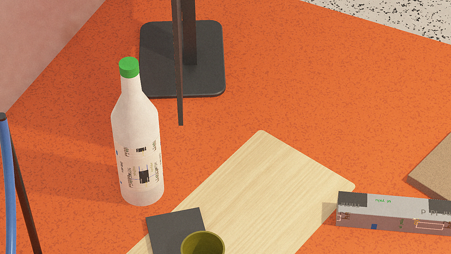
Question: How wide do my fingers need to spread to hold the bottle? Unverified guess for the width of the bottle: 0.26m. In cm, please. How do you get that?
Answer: Depth ~ 142.4 cm
Edge pixels: (113, 133), (159, 129)
Apparent span = sqrt((159 - 113)**2 + (133 - 129)**2) = 46 px
Focal length ~ 890 px
Real span = depth * apparent span / focal length = 142.4 * 46 / 890 = 7.4 cm
